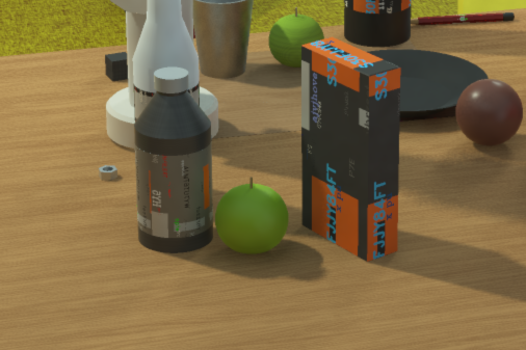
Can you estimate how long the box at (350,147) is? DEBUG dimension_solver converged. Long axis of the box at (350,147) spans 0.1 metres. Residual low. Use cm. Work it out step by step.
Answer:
True span ≈ 10.0 cm (from the question)
Answer: 10.0 cm
